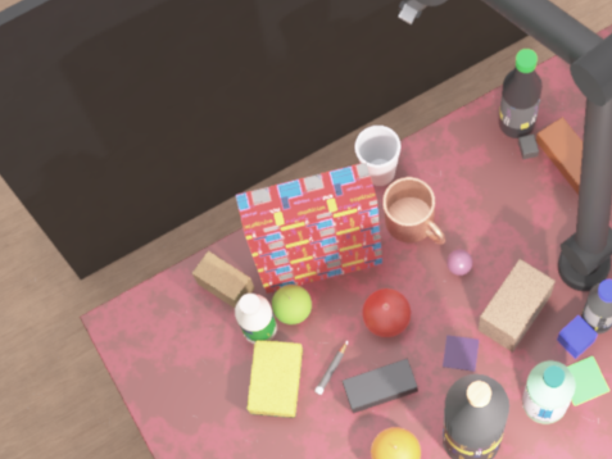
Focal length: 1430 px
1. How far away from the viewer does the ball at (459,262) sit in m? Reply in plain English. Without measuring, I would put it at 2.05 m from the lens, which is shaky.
Approximately 2.2 m.
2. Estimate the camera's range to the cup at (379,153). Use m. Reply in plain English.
Depth: 2.29 m.
